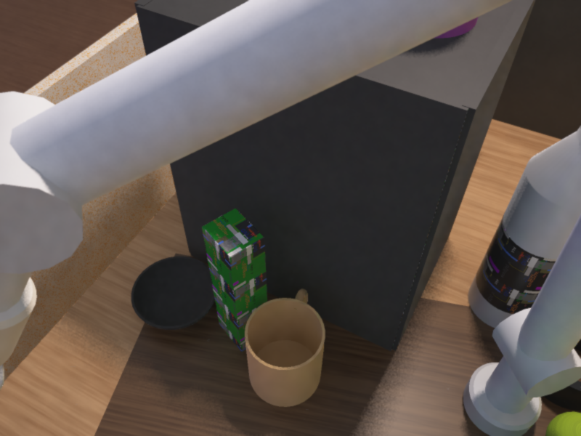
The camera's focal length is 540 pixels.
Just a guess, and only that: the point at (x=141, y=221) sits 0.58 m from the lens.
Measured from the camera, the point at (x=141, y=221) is 1.02 m away.
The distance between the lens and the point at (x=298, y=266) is 0.65 m.
